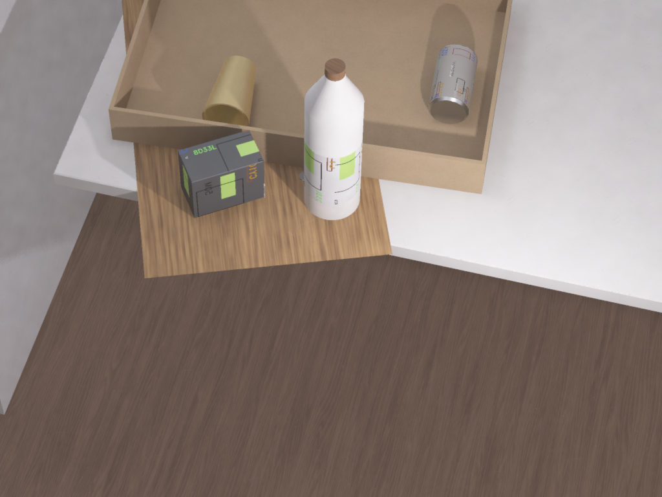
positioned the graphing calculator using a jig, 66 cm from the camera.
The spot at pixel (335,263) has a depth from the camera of 371 cm.
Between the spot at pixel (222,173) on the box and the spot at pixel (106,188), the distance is 22 cm.
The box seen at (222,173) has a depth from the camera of 268 cm.
